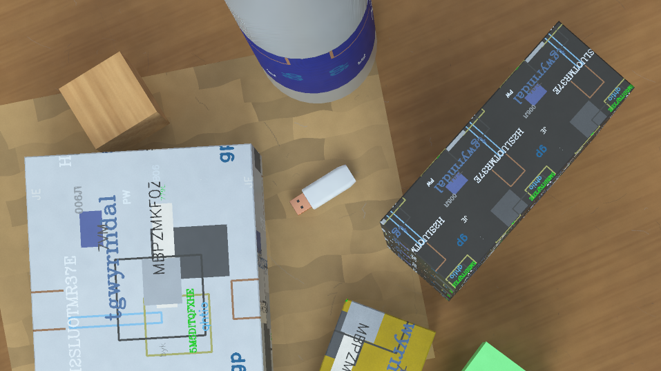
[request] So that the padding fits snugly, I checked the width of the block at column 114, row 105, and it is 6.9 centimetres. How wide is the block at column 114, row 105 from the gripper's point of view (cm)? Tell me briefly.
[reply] 6.9 centimetres
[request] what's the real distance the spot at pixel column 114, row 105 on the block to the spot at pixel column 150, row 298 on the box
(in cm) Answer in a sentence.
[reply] I get 18.1 centimetres.
